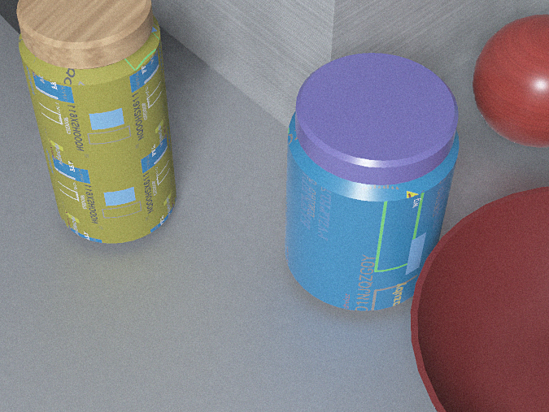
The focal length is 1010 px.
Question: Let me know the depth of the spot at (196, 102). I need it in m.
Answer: 0.591 m

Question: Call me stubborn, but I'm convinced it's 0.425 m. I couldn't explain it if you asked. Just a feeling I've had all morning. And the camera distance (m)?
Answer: 0.591 m

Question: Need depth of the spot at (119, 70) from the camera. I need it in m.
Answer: 0.434 m

